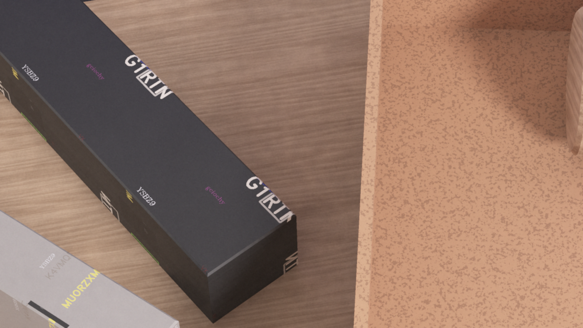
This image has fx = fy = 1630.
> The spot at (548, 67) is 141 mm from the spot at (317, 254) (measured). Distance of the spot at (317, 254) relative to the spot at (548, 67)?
141 mm.
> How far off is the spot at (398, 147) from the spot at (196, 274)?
Around 117 mm.
